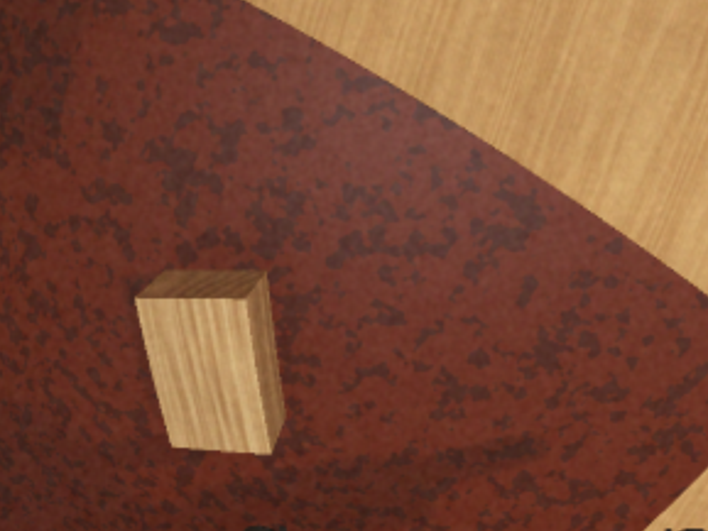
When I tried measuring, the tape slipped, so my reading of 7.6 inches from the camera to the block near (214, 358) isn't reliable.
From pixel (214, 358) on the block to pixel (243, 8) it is 3.2 inches.
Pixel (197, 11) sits 5.2 inches from the camera.
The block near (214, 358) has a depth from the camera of 5.7 inches.
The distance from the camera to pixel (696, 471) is 6.2 inches.
